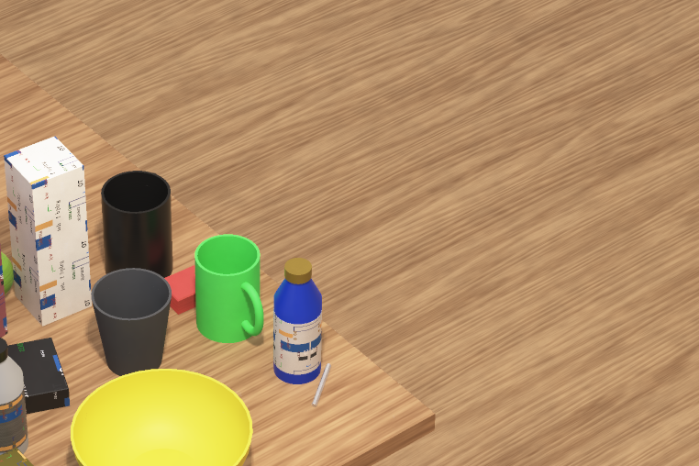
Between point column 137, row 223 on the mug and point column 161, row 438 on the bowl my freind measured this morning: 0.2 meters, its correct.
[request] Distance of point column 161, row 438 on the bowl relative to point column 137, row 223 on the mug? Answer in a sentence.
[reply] I'll go with the given 0.2 meters.
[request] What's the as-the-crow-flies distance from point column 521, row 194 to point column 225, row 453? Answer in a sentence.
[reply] It comes to 1.28 meters.
